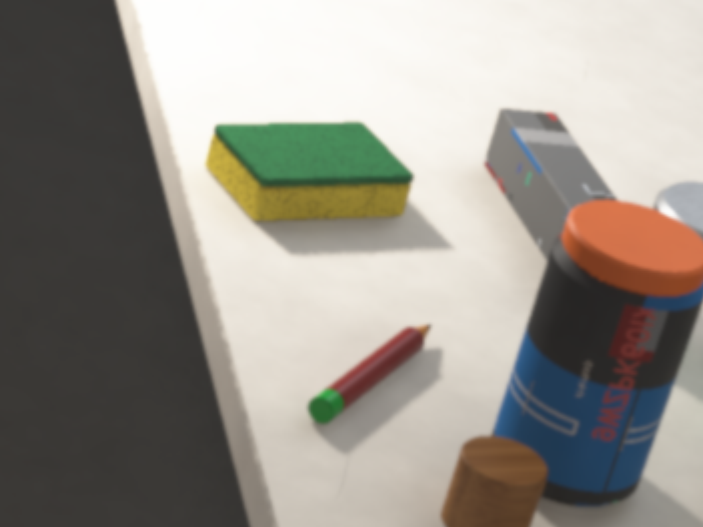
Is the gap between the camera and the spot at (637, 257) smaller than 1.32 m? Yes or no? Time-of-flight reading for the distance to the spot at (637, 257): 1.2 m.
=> Yes.
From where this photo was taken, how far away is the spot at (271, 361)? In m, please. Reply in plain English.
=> The z-distance from the camera to the spot at (271, 361) is 1.29 m.
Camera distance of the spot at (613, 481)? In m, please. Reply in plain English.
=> Relative to the camera, the spot at (613, 481) sits at a depth of 1.24 m.
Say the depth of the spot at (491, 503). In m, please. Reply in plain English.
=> The spot at (491, 503) sits 1.19 m from the camera.
